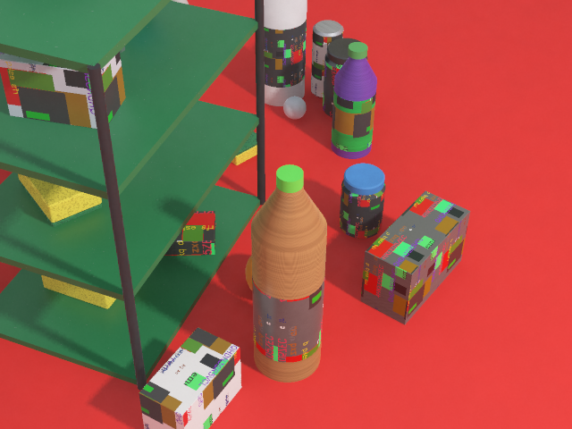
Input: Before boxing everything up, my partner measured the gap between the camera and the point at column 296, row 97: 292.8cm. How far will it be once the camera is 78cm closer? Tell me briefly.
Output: It works out to 214.8cm.
